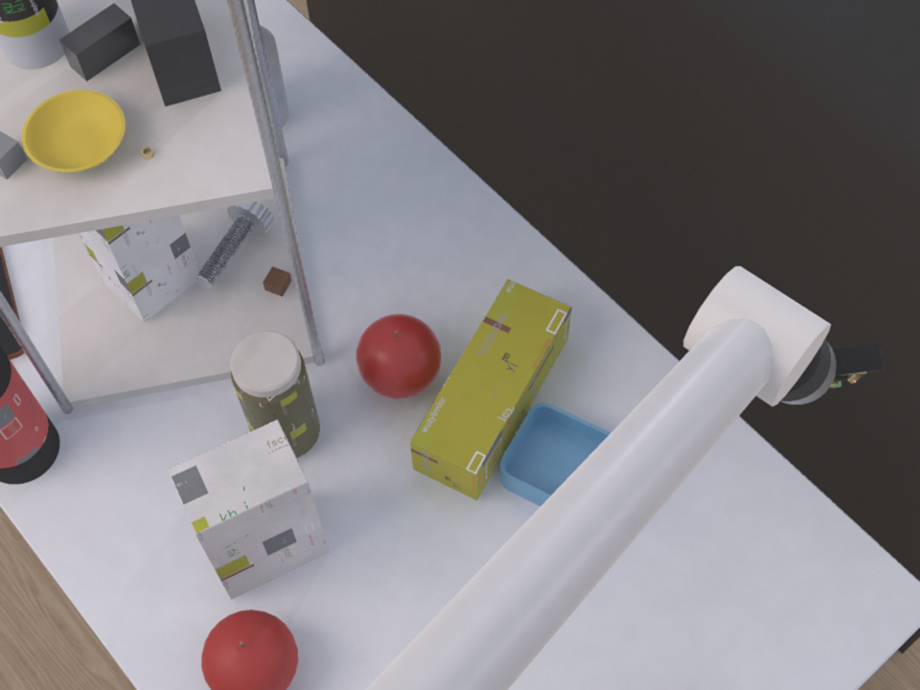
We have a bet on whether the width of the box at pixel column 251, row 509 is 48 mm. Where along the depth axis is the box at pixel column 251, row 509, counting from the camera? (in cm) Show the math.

Actual size ≈ 9.8 cm
Opposite edges: (197, 535), (308, 484)
Size in the image = √((308 - 197)² + (535 - 484)²) = 122 px
Focal length ≈ 1300 px
Distance from the camera = focal length × actual size / size in the image = 1300 × 9.8 / 122 = 104.4 cm
